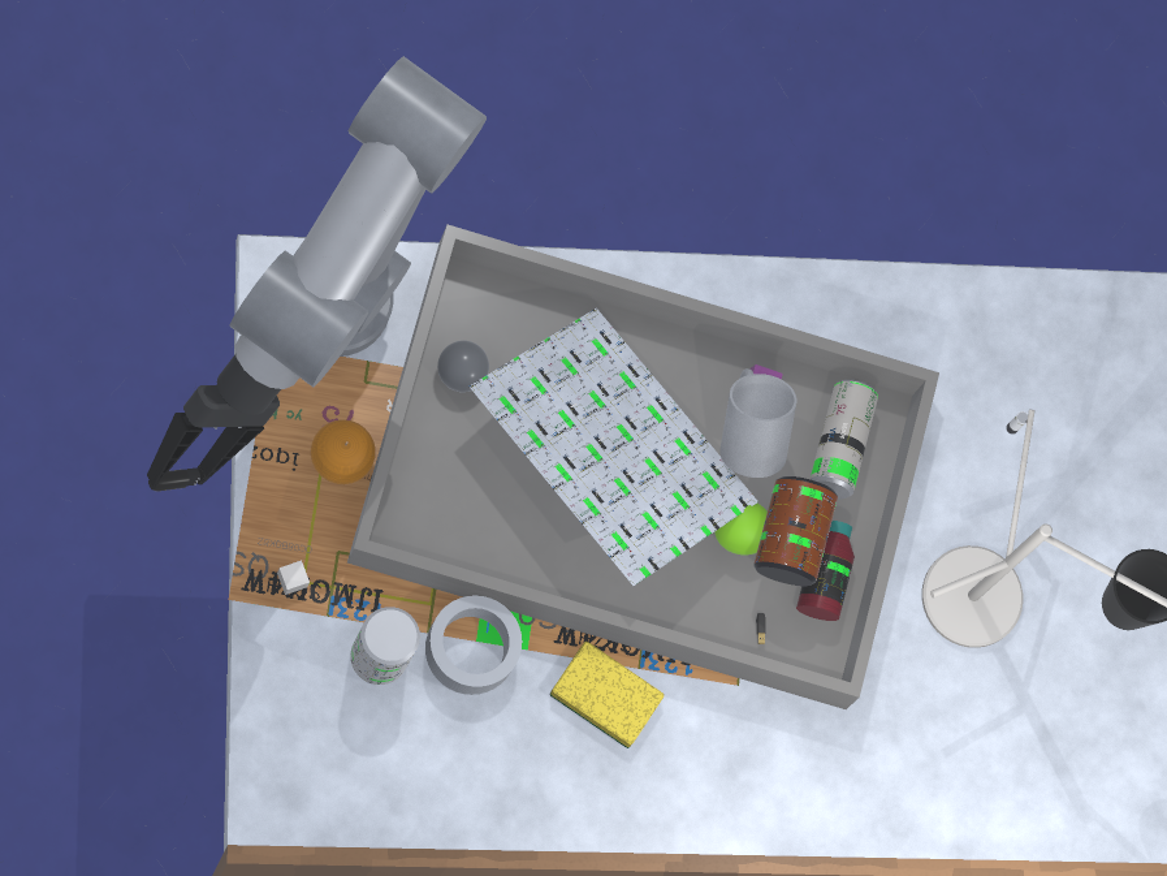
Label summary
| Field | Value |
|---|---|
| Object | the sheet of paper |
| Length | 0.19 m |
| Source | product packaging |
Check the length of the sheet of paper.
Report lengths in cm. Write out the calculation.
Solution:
Actual size ≈ 19.0 cm (as stated)
So the length is 19.0 cm.
